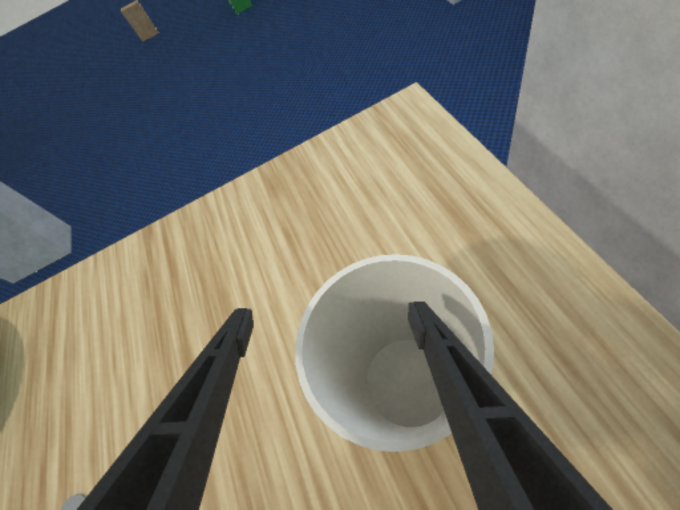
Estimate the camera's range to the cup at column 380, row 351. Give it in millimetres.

224 millimeters

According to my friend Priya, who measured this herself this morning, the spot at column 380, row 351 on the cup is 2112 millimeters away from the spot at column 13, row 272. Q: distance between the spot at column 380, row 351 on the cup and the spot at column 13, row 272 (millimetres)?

2112 millimeters

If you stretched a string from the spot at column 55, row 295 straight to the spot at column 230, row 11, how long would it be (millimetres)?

2836 millimeters

